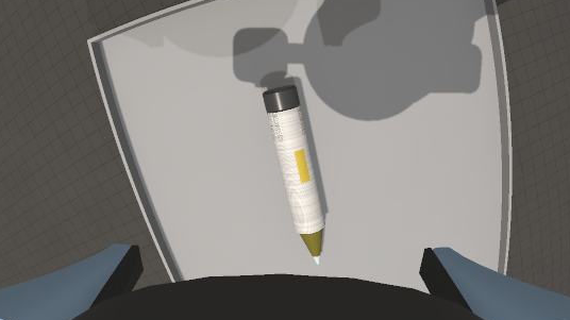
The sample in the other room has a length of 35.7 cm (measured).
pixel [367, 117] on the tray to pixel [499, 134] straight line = 9.1 cm
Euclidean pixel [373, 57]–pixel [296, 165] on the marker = 7.4 cm
